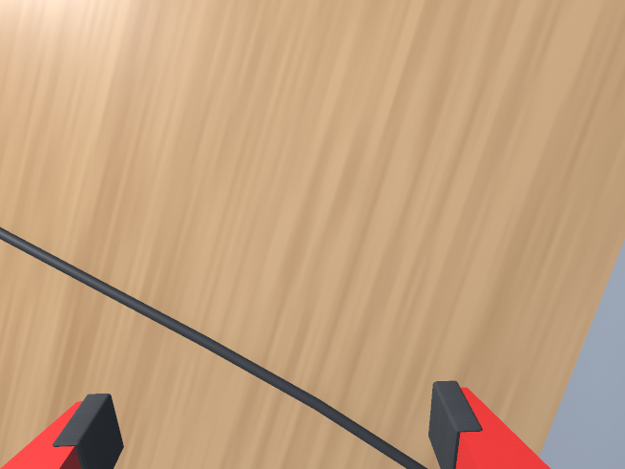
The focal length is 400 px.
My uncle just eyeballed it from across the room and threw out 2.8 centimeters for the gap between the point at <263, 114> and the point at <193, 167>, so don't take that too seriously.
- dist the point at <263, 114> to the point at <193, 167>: 2.6 centimeters
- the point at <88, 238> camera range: 12.3 centimeters
